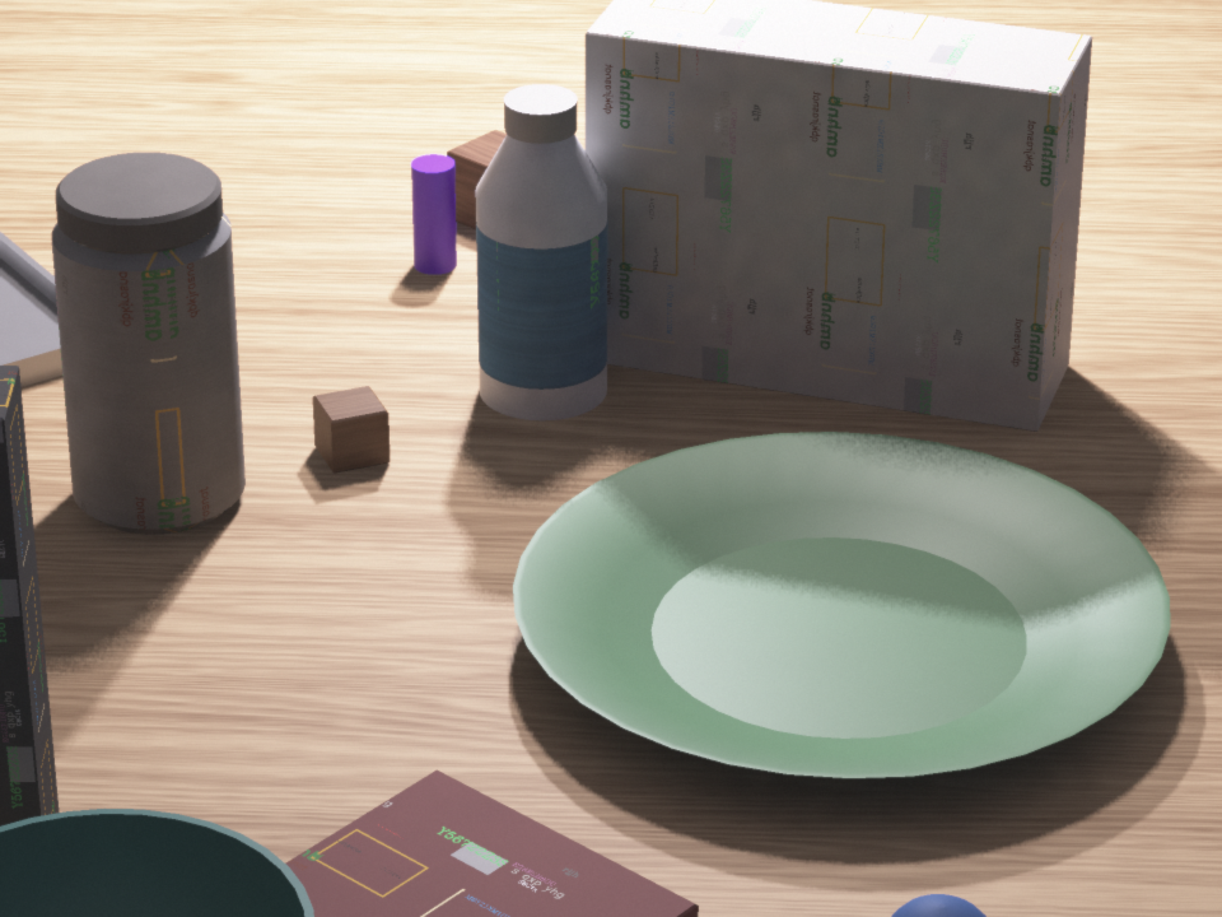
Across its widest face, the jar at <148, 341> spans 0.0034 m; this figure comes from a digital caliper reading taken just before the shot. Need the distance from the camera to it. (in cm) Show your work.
0.0034 m can't be right, so I'll go by the picture.
Real size ≈ 6.9 cm
Endpoints: (60, 348), (237, 338)
Size in pixels = √((237 − 60)² + (348 − 338)²) = 177 px
Focal length ≈ 3630 px
Depth = focal length × real size ÷ size in pixels = 3630 × 6.9 ÷ 177 = 141.5 cm
